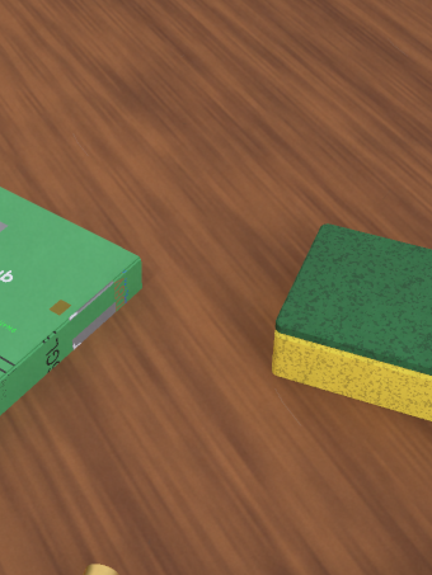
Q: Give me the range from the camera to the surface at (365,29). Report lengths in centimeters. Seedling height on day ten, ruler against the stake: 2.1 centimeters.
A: about 70.3 centimeters
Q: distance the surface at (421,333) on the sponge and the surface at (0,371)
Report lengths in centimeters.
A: about 17.4 centimeters
